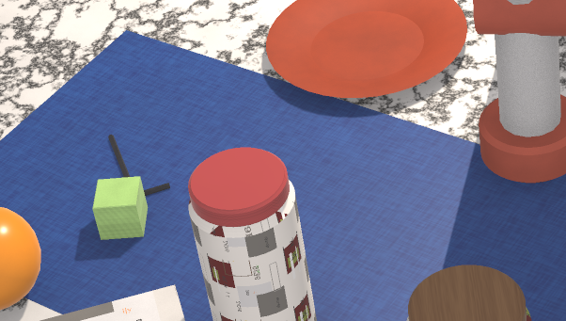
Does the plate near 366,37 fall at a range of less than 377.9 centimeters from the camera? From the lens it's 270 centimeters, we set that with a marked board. Yes.
